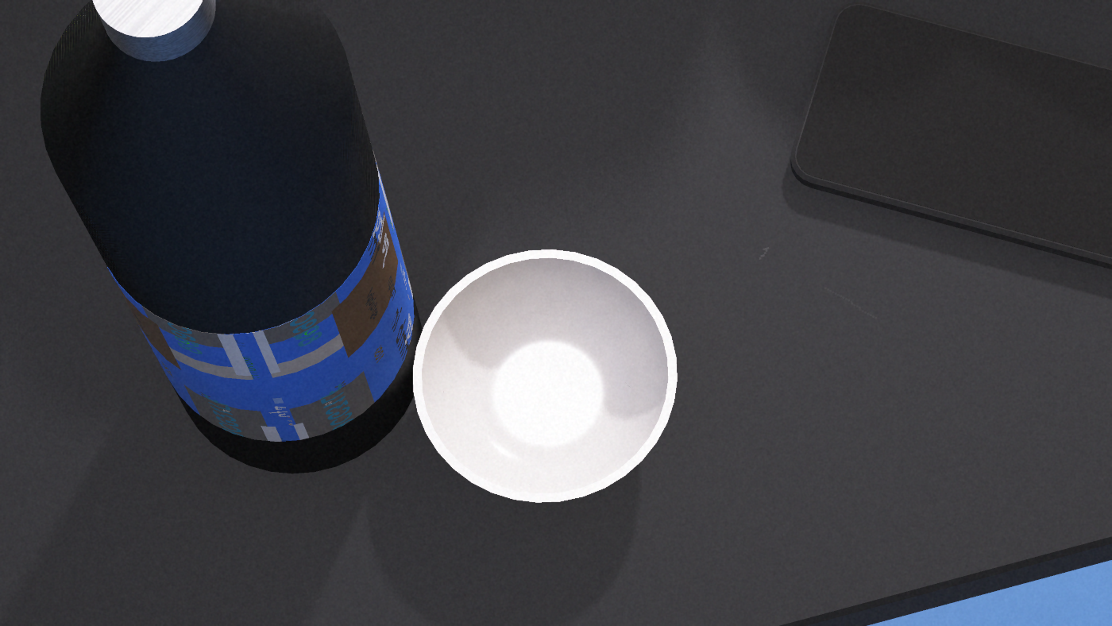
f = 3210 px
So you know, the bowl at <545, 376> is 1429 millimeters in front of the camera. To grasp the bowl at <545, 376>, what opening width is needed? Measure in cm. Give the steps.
Depth: about 142.9 cm (your figure)
Edge pixels: (413, 375), (676, 375)
Apparent size = 676 - 413 = 263 px
Physical size = depth * apparent size / focal length = 142.9 * 263 / 3210 = 11.7 cm
